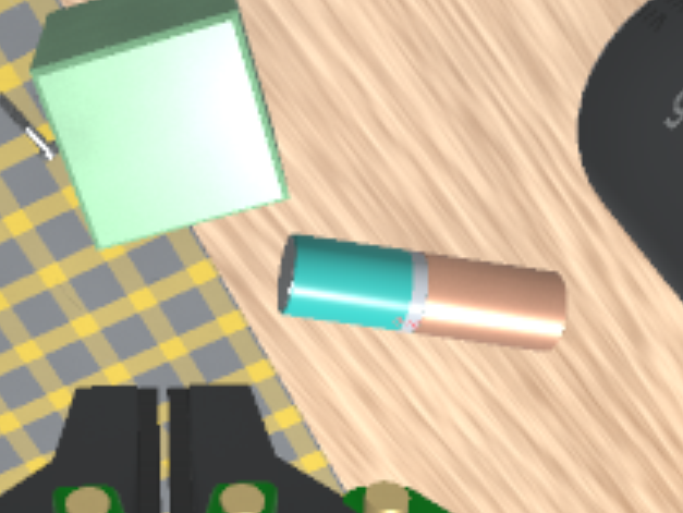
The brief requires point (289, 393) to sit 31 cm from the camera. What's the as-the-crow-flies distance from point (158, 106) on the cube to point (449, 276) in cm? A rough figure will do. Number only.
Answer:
10
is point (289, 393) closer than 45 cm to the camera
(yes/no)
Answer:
yes
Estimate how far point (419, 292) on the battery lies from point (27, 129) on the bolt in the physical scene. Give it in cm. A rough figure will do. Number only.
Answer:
10
